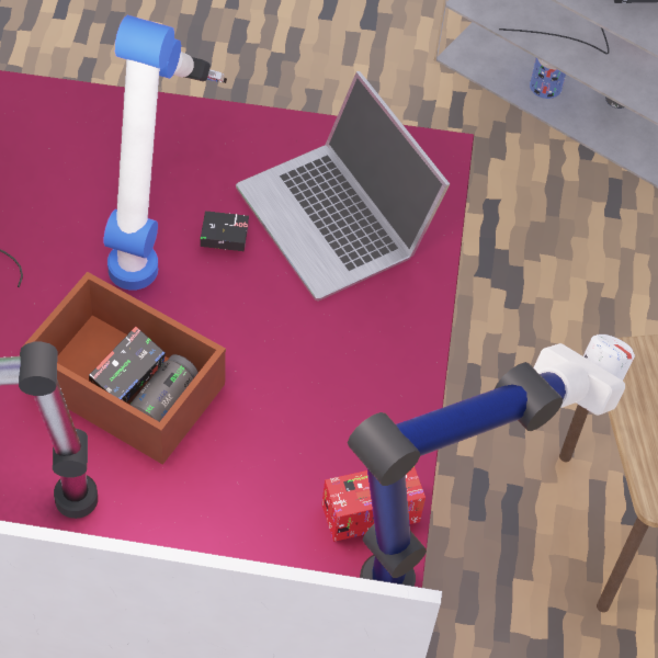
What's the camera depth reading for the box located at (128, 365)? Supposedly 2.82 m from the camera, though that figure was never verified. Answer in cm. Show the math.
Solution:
Actual span ≈ 7.9 cm
Endpoints: (111, 352), (144, 383)
Span in the image = √((144 - 111)² + (383 - 352)²) = 45 px
Focal length ≈ 1670 px
Depth = focal length · actual span / span in the image = 1670 · 7.9 / 45 = 293.2 cm
